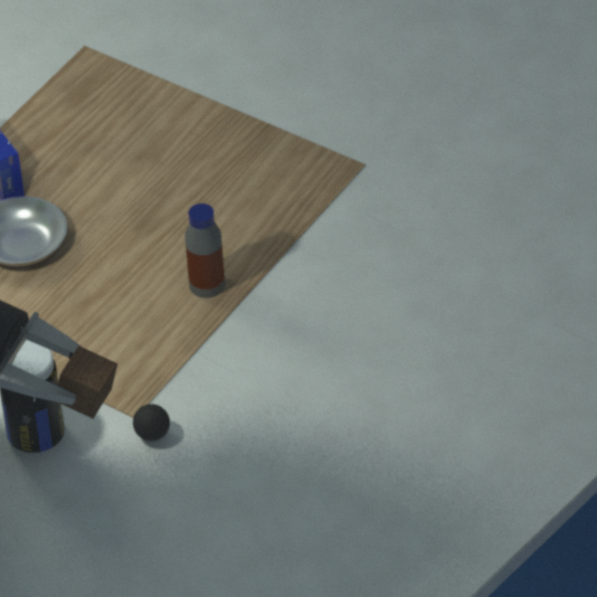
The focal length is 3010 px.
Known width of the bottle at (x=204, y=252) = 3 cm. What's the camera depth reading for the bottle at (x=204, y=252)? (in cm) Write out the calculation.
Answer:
True size ≈ 3.0 cm (given)
Edge pixels: (186, 252), (222, 249)
Apparent size = √((222 - 186)² + (252 - 249)²) = 36 px
Distance from the camera = focal length · true size / apparent size = 3010 · 3.0 / 36 = 250.8 cm
